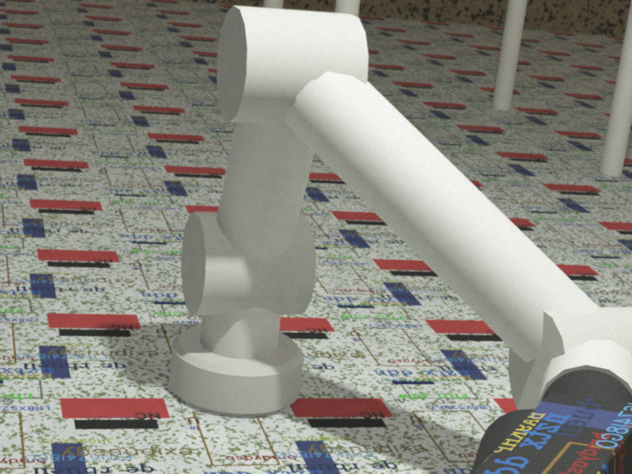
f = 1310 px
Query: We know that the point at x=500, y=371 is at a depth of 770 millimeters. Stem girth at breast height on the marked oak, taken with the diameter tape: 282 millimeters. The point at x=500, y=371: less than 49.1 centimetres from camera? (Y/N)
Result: N
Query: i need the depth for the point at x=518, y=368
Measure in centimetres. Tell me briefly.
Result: The depth is 58.7 centimetres.
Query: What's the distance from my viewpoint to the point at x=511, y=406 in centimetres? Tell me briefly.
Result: It's 72.3 centimetres away.
